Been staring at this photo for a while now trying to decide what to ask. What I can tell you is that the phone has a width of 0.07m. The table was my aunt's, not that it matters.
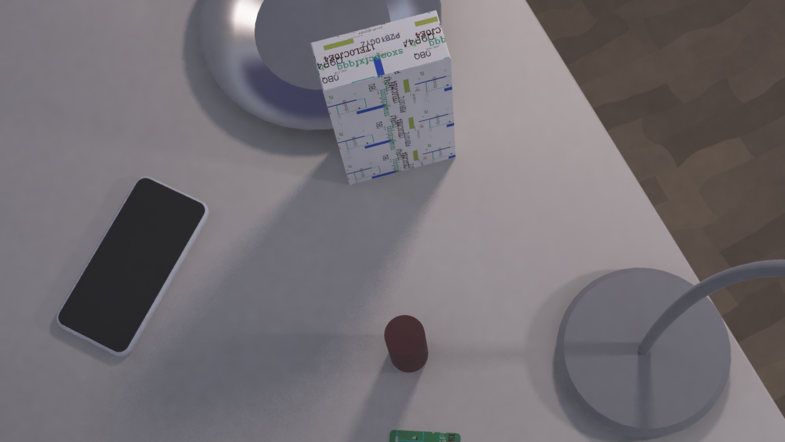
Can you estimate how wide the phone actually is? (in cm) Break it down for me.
Real size = 7.0 cm (your figure)
Answer: 7.0 cm
